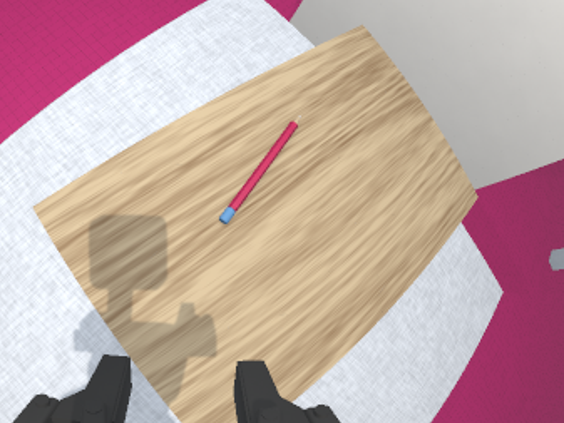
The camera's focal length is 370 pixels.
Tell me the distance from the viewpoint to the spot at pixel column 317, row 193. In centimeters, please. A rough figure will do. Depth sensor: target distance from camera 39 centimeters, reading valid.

39

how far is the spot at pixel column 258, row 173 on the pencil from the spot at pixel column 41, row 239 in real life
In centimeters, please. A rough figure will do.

22

